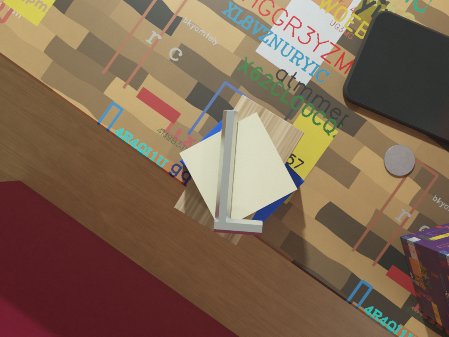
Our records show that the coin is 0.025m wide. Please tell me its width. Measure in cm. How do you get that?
True span ~ 2.5 cm (as stated)
No estimate is needed, so the answer is 2.5 cm.
